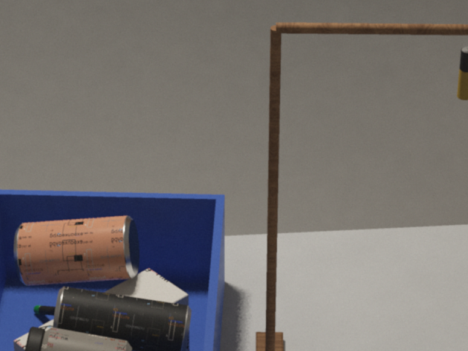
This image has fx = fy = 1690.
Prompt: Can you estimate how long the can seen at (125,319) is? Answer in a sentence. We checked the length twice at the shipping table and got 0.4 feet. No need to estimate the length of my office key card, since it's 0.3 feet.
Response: The true length of the can seen at (125,319), not its pixel size, is 0.4 feet.

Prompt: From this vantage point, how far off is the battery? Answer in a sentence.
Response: The depth of the battery is 4.7 feet.

